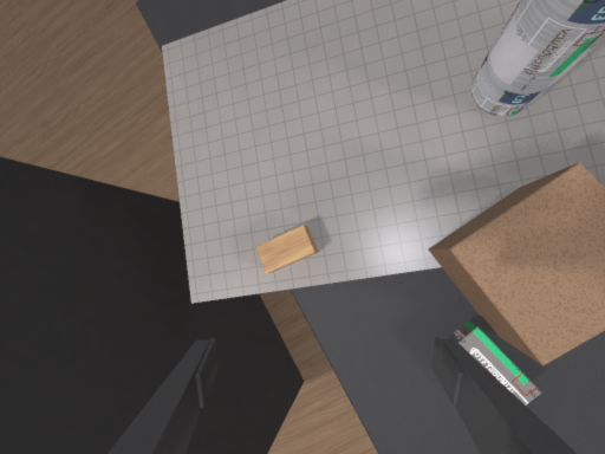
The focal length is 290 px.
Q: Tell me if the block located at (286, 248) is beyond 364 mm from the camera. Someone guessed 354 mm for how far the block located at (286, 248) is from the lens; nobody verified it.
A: no
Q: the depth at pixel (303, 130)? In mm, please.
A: 296 mm
